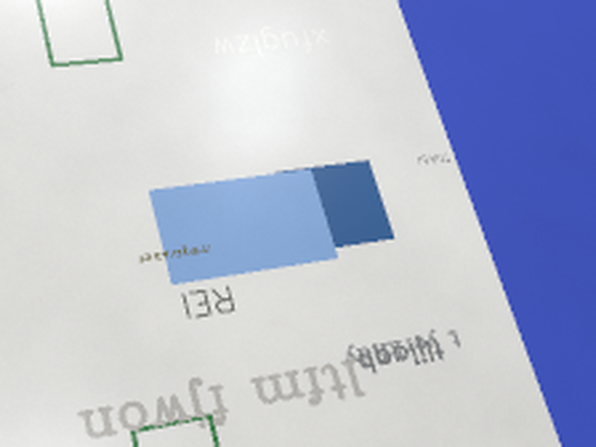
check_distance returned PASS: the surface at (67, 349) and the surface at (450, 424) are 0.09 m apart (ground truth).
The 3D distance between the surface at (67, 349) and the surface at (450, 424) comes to 0.09 m.
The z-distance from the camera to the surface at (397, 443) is 0.184 m.
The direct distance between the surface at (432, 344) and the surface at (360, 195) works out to 0.041 m.
